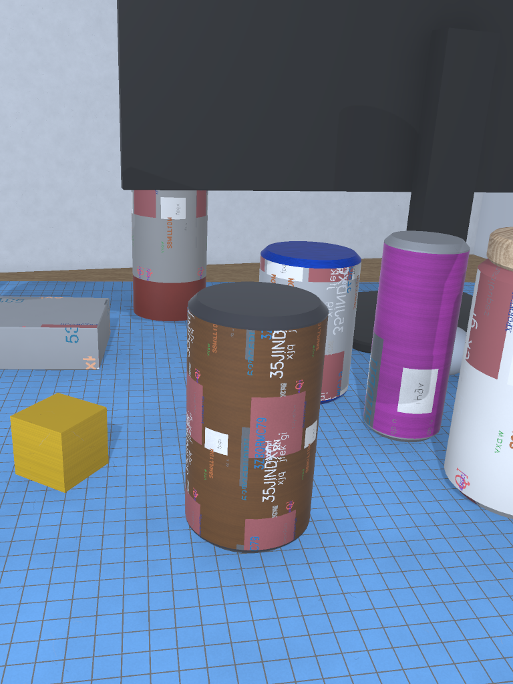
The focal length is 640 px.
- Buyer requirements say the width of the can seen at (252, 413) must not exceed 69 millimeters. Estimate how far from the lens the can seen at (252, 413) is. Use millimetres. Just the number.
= 281
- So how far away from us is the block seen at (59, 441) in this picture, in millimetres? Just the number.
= 342
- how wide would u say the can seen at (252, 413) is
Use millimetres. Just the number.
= 63
